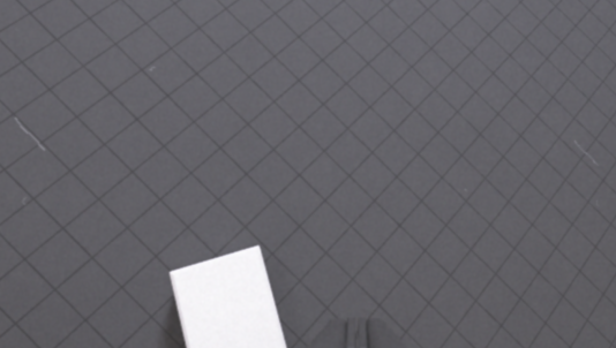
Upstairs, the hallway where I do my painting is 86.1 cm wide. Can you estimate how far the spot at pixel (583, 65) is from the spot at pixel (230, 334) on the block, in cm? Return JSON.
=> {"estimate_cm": 27}
